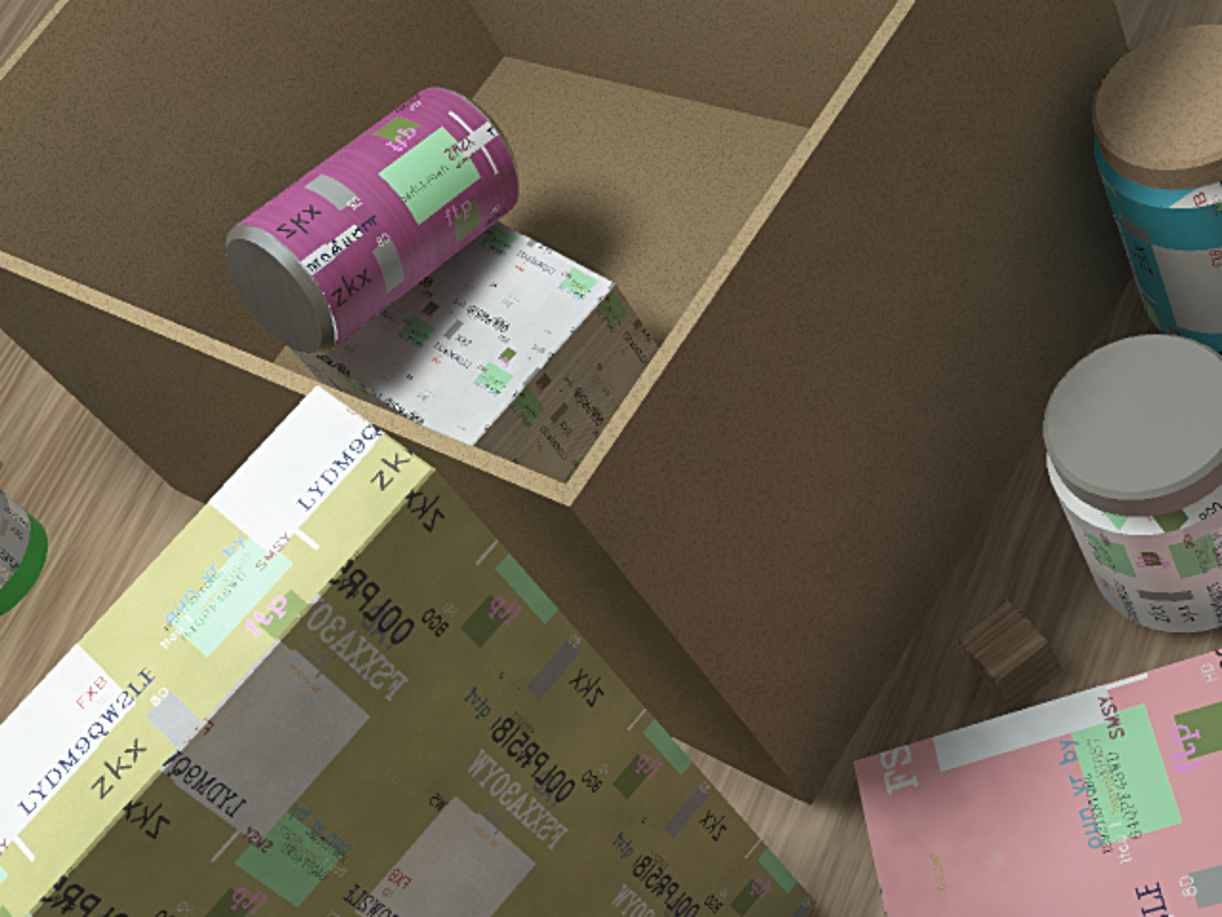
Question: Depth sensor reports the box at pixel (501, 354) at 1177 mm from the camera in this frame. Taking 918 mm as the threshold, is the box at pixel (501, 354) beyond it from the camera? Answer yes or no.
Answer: yes

